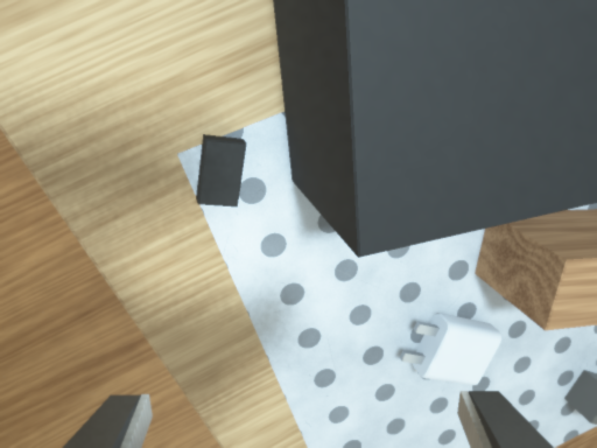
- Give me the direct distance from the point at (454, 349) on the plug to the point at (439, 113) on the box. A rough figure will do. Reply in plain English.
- Between the point at (454, 349) on the plug and the point at (439, 113) on the box, the distance is 0.2 metres.
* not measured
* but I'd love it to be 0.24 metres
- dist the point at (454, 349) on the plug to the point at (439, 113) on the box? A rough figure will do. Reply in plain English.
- A string stretched from the point at (454, 349) on the plug to the point at (439, 113) on the box would measure 0.2 metres.
